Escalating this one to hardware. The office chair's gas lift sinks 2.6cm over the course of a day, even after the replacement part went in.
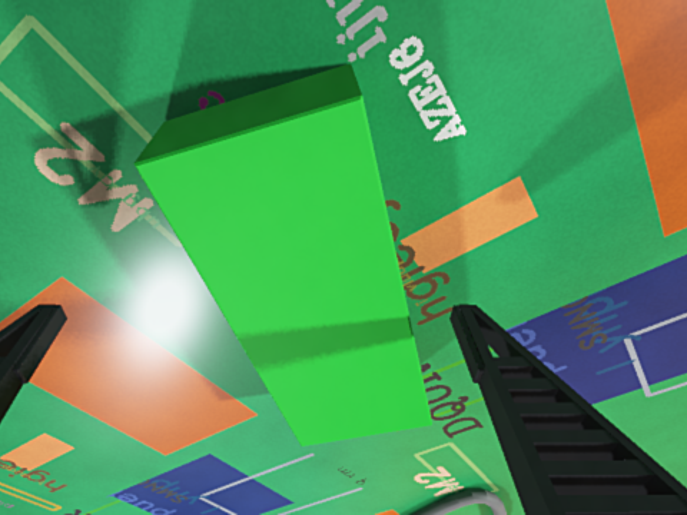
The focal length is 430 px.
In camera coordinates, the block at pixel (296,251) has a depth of 7.8cm.
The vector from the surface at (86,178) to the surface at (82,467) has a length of 13.1cm.
